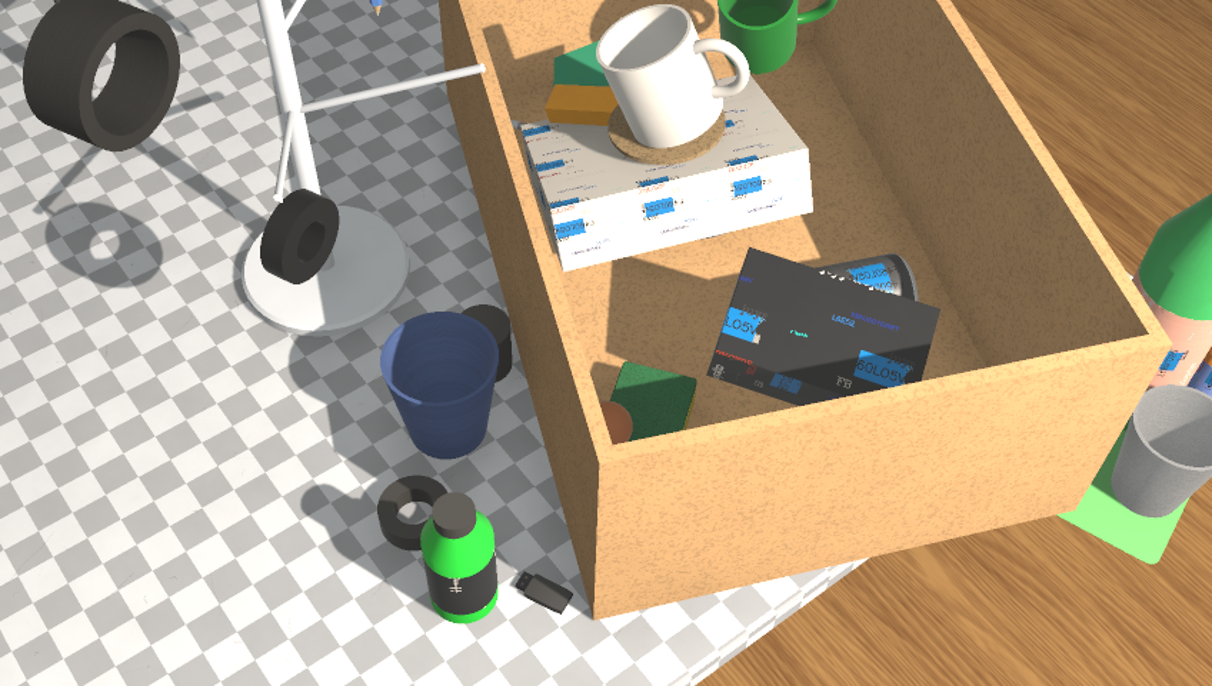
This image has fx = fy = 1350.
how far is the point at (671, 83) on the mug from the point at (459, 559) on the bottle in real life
Approximately 0.4 m.
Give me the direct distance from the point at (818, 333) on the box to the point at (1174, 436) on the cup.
Roughly 0.305 m in a straight line.
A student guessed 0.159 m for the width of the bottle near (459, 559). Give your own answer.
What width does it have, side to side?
The bottle near (459, 559): about 0.05 m.
